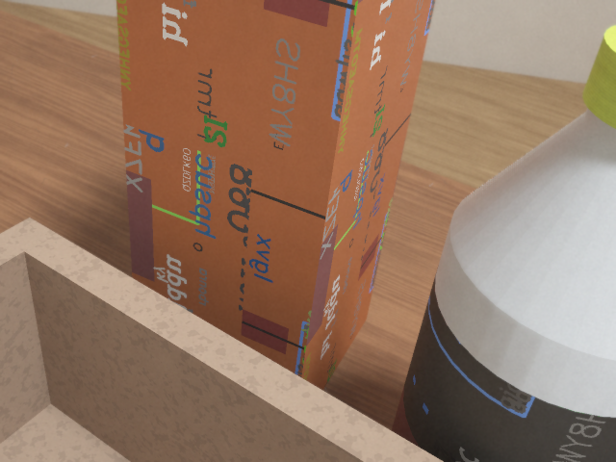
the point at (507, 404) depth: 0.16 metres
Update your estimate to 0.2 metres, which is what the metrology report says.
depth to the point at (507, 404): 0.2 metres
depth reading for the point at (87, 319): 0.26 metres
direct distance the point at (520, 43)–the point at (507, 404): 2.95 metres
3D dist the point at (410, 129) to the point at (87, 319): 2.33 metres
